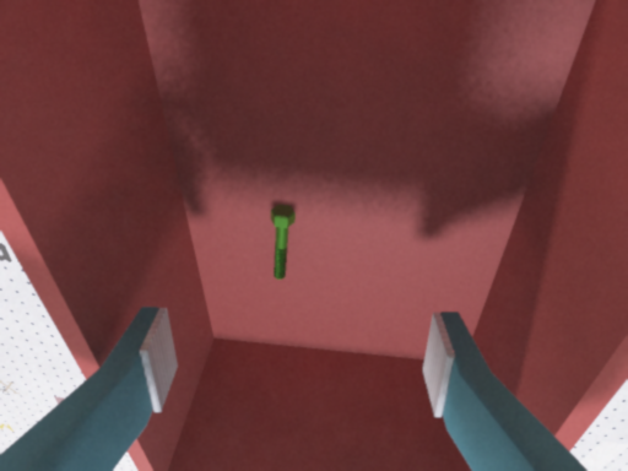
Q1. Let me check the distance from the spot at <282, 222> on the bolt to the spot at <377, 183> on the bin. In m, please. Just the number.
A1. 0.035

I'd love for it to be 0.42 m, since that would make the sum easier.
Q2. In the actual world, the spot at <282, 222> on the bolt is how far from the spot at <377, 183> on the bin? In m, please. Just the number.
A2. 0.035

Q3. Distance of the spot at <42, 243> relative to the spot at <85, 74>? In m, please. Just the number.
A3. 0.04

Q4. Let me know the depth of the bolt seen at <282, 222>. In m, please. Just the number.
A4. 0.161

